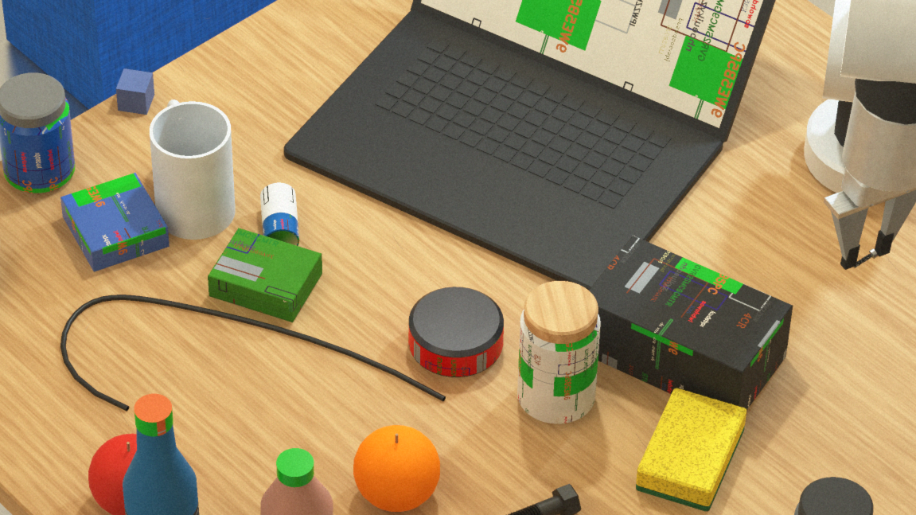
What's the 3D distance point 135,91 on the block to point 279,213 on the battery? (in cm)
22
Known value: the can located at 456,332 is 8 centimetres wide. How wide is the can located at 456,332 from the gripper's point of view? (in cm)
8
